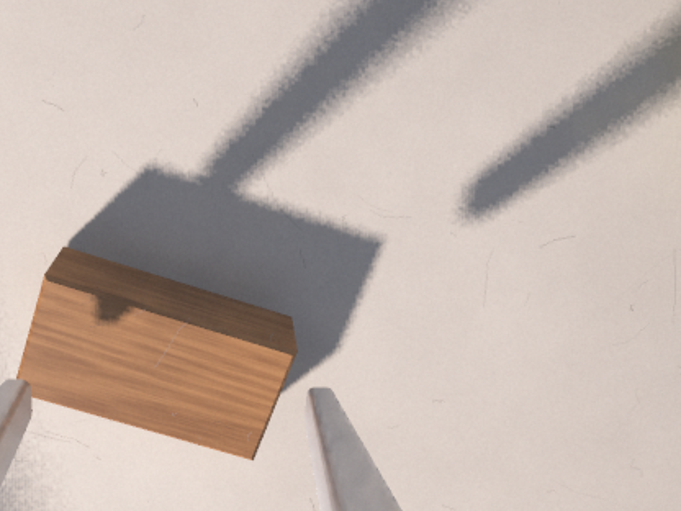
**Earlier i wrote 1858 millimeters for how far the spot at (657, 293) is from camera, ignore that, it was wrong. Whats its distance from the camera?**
I'd estimate 235 millimeters.

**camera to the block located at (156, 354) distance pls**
About 193 millimeters from the camera.

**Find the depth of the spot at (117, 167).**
I'd say 198 millimeters.

